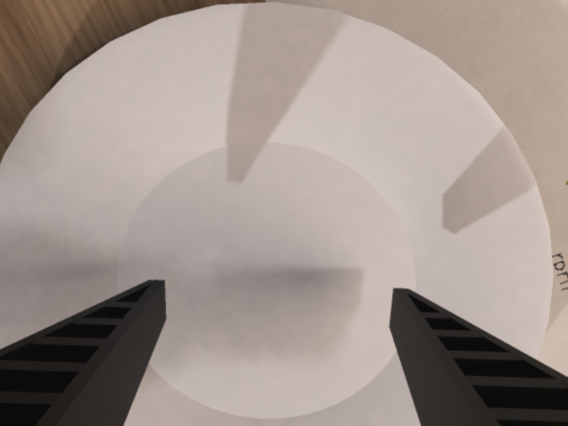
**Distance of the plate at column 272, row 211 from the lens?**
Looks like 6 inches.

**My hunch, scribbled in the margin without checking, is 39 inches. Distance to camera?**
Its depth is about 6 inches.

